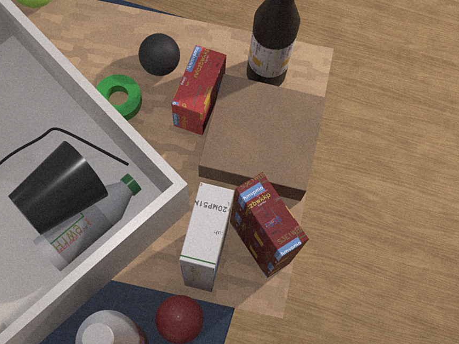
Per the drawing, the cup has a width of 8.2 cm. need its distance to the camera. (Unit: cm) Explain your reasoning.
Actual size ≈ 8.2 cm (as stated)
Opposite edges: (25, 218), (89, 165)
Size in pixels = √((89 - 25)² + (218 - 165)²) = 83 px
Focal length ≈ 590 px
Distance = focal length · actual size / size in pixels = 590 · 8.2 / 83 = 58.3 cm
